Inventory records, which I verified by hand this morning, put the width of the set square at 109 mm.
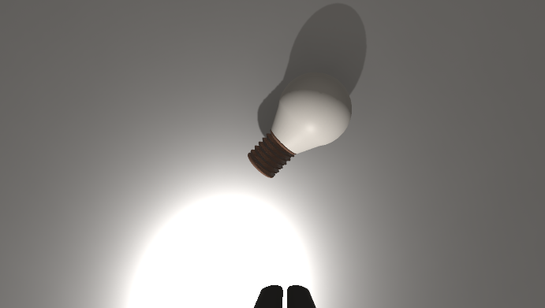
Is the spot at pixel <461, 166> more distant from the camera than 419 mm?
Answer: No
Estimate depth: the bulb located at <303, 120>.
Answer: The bulb located at <303, 120> sits about 293 mm away.
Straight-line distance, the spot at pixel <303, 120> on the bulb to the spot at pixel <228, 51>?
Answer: Estimated: 83 mm.
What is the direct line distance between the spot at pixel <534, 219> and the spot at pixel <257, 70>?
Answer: The distance is about 254 mm.
